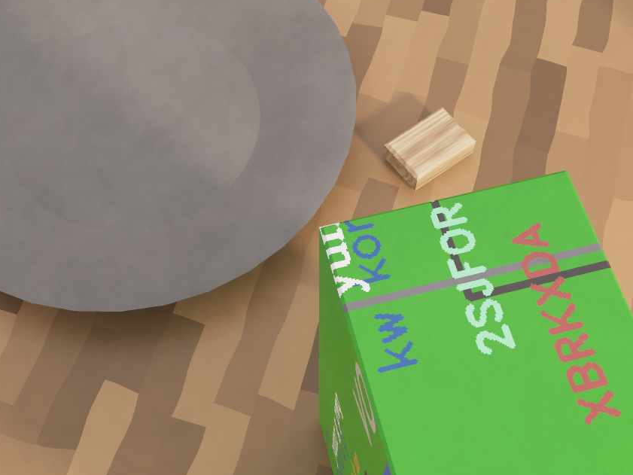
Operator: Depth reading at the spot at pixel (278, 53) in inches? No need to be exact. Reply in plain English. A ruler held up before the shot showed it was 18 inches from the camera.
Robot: Relative to the camera, the spot at pixel (278, 53) sits at a depth of 18 inches.
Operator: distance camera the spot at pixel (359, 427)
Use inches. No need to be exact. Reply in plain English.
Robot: Relative to the camera, the spot at pixel (359, 427) sits at a depth of 9 inches.
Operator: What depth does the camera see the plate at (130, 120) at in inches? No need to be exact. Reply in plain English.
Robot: The camera depth at the plate at (130, 120) is 18 inches.
